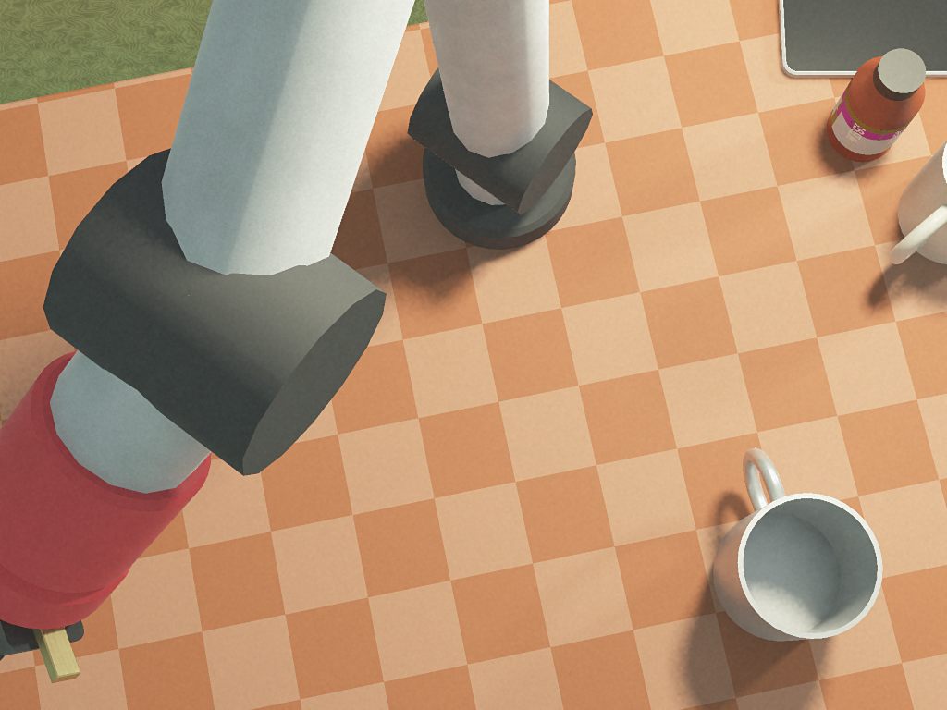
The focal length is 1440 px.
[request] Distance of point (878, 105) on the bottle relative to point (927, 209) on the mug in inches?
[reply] About 3 inches.
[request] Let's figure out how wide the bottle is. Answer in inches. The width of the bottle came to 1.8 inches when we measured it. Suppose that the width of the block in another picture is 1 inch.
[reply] 1.8 inches.
